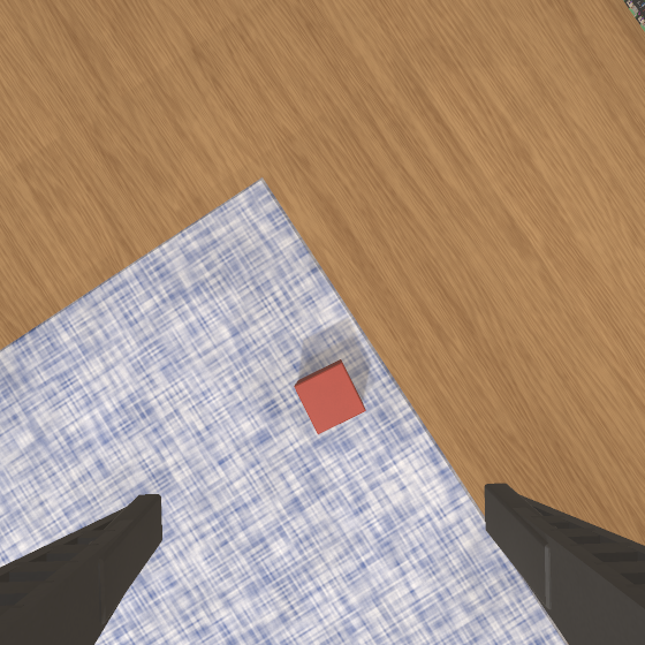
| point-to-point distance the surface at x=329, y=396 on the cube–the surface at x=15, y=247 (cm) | 127.6 |
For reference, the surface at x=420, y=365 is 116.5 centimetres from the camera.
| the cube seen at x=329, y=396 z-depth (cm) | 26.1 |
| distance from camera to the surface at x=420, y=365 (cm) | 116.5 |
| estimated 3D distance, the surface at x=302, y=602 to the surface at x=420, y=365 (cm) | 91.8 |
